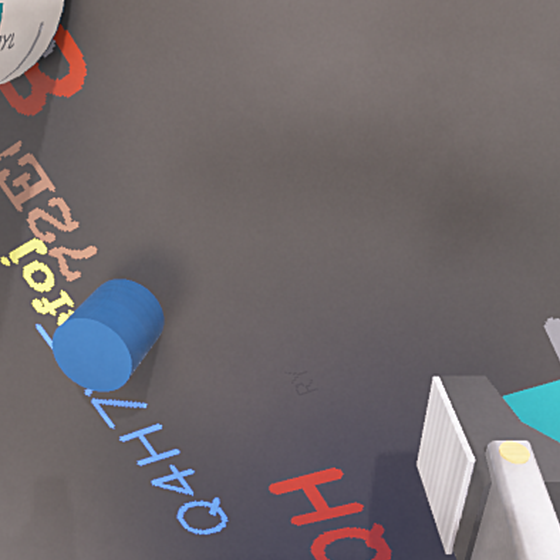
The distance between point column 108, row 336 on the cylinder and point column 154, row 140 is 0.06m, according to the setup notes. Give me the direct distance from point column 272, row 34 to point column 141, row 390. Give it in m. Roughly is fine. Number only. 0.13
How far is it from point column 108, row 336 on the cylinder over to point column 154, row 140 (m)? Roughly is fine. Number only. 0.06
